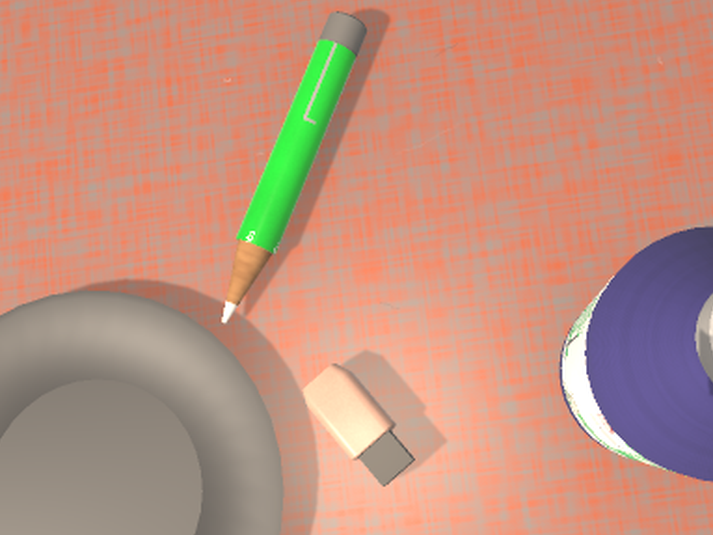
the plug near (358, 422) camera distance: 0.338 metres
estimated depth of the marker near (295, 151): 0.361 metres
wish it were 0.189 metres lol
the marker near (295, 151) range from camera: 0.361 metres
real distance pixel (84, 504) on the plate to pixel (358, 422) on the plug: 0.119 metres
